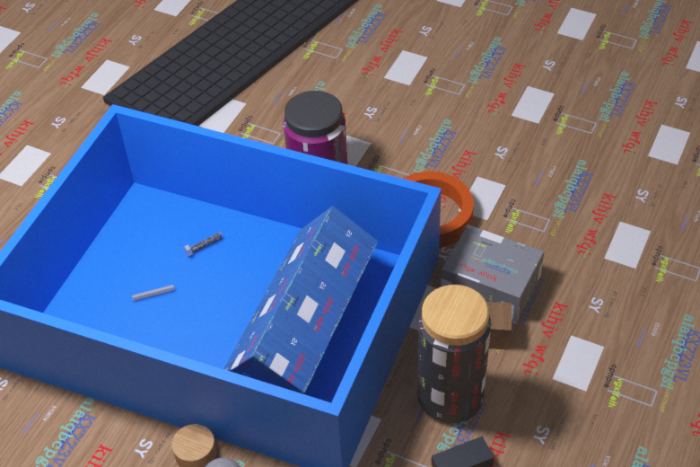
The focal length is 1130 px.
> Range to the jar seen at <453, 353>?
106.1 centimetres
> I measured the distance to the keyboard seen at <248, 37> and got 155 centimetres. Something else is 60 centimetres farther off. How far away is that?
215 centimetres
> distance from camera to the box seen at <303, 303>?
116 centimetres
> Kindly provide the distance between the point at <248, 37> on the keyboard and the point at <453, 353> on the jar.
66.3 centimetres
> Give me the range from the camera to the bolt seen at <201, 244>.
131.6 centimetres
